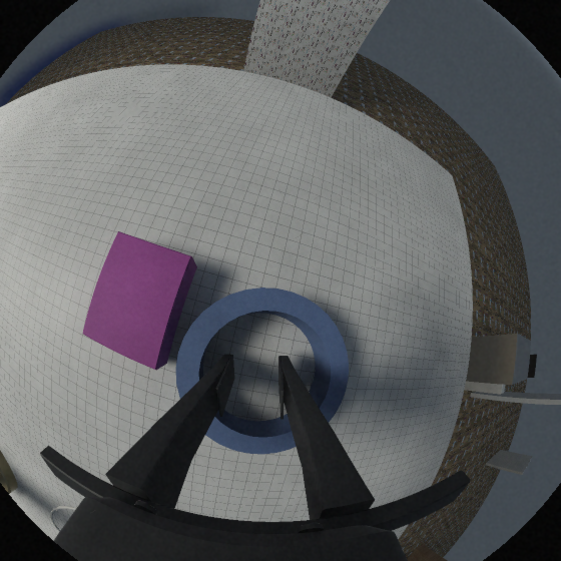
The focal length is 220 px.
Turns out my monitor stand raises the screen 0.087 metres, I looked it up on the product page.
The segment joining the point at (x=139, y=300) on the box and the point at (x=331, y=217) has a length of 0.152 metres.
